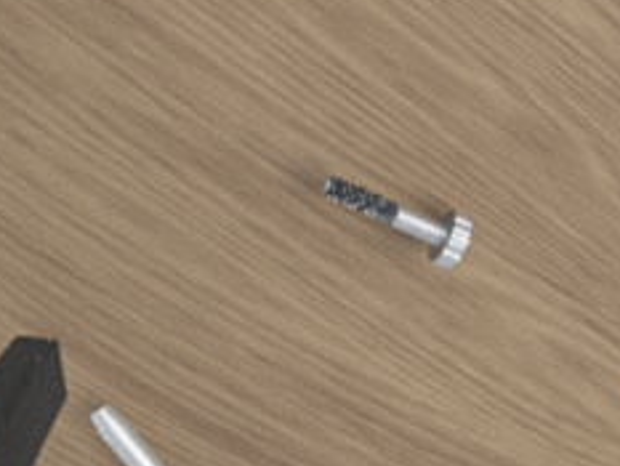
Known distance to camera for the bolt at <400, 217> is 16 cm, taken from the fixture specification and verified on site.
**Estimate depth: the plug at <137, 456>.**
The depth is 19.6 cm.

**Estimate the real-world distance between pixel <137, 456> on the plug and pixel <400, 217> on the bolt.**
It comes to 10.6 cm.

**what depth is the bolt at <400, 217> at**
Depth: 16 cm.

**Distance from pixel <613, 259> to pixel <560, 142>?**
Straight line: 3.7 cm.

